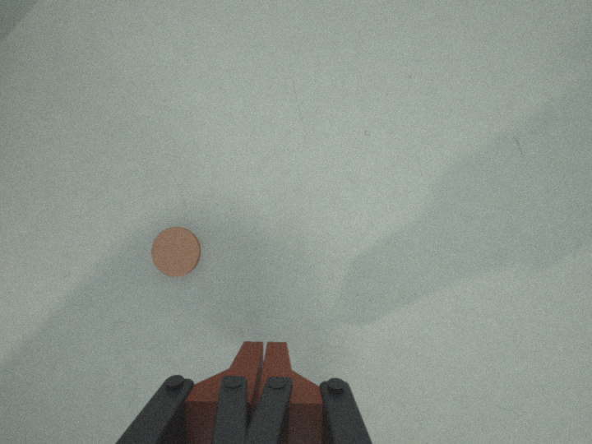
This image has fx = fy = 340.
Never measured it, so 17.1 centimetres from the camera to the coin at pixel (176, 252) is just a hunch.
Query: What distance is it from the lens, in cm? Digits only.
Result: 13.3
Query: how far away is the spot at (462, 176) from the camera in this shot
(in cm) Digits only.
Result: 12.7
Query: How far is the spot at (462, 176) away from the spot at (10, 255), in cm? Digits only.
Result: 18.6
